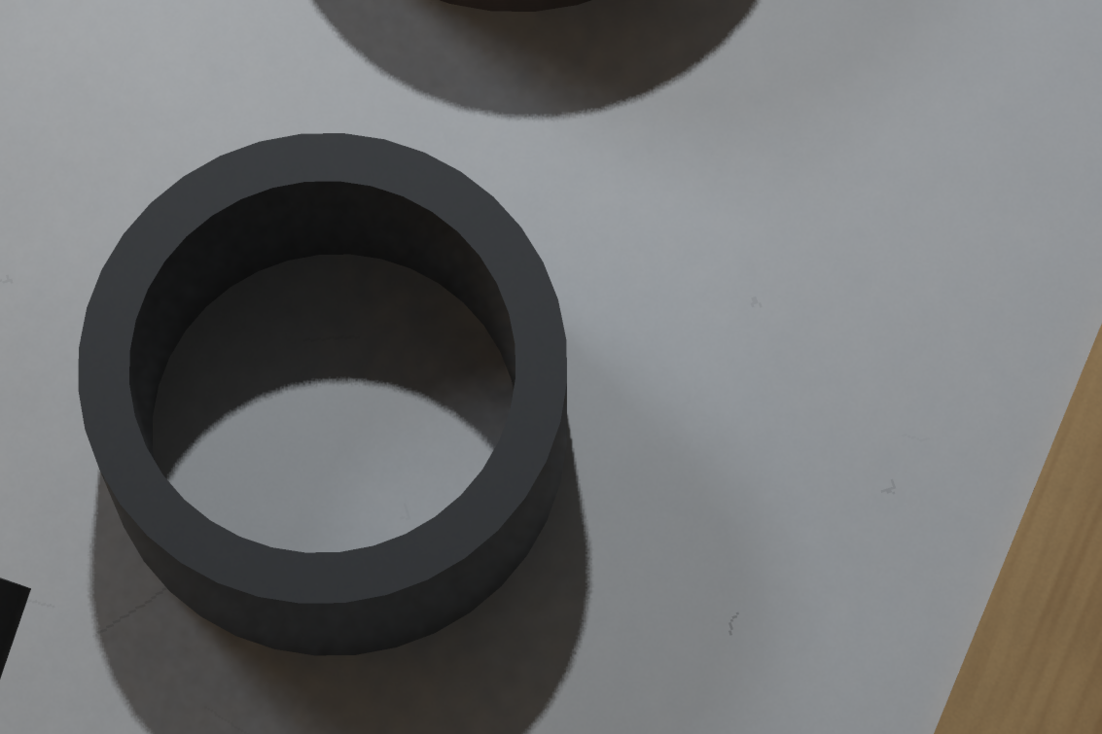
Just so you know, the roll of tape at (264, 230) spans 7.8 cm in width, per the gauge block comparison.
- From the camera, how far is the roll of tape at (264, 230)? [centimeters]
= 69.1
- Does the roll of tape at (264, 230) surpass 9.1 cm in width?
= no
